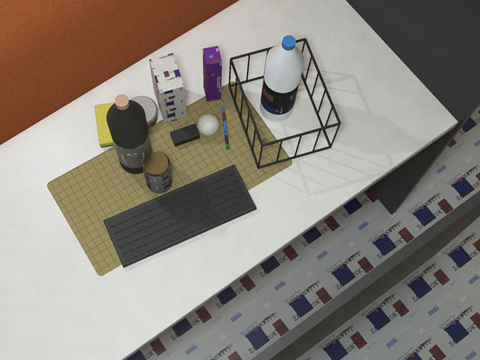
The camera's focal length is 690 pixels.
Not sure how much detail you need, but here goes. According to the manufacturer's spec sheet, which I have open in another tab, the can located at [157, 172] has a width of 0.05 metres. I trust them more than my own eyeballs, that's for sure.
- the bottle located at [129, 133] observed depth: 1.22 metres
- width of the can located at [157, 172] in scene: 0.05 metres
